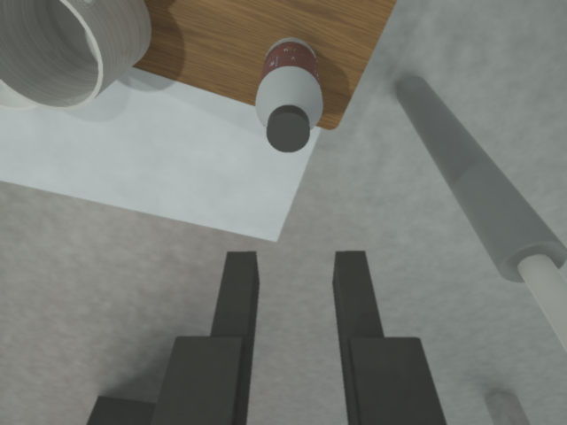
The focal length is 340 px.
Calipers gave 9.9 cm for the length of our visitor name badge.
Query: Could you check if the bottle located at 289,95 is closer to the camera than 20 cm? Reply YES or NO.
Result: NO
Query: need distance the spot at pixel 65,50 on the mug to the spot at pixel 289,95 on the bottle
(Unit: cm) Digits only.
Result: 23.4
